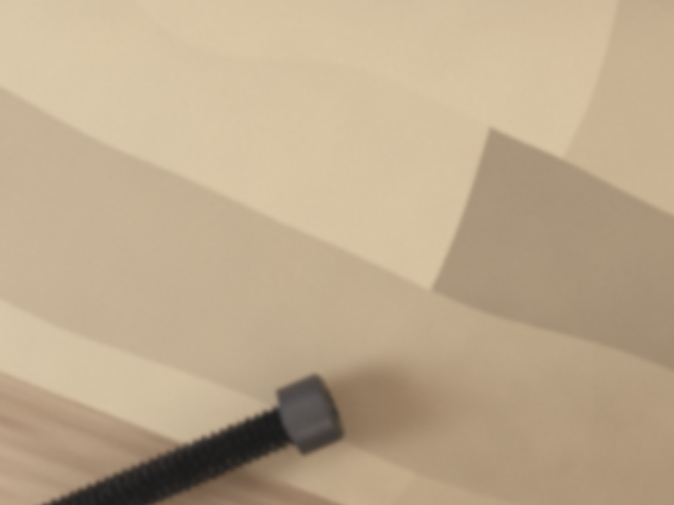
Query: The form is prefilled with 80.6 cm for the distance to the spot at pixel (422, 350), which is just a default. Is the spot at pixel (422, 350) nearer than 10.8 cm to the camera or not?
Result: Nope.
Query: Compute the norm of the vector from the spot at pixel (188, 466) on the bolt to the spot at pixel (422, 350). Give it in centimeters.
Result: 3.3
